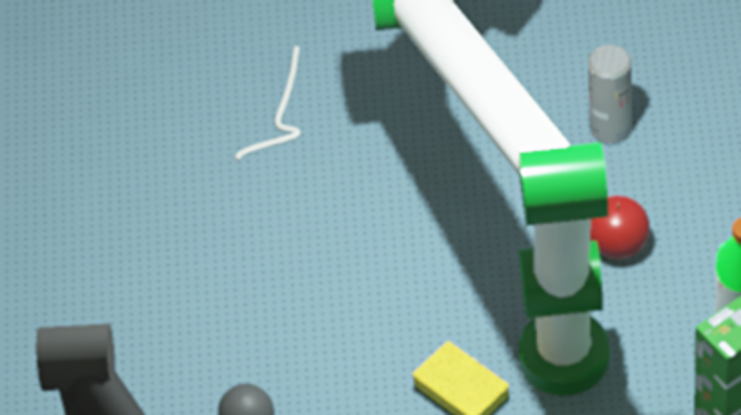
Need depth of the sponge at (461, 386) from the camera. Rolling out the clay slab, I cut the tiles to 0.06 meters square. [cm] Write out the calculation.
True size ~ 6.9 cm
Opposite edges: (444, 408), (478, 362)
Size in the image = sqrt((478 - 444)**2 + (408 - 362)**2) = 57 px
Focal length ~ 3460 px
Depth = focal length * true size / size in the image = 3460 * 6.9 / 57 = 418.8 cm
